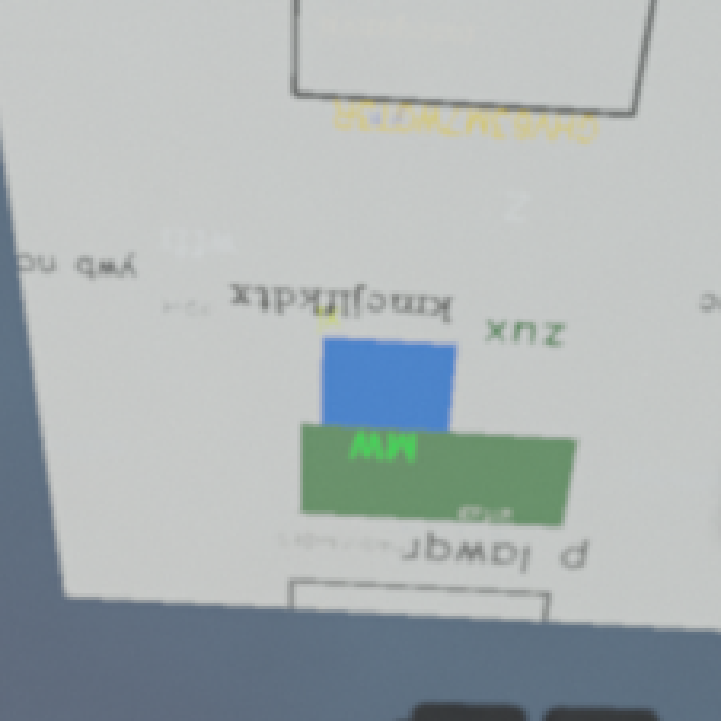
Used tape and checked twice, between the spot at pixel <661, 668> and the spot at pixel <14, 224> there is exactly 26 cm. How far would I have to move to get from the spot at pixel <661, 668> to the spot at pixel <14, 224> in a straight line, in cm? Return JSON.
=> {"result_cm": 26}
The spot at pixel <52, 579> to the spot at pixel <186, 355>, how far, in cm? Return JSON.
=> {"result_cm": 10.2}
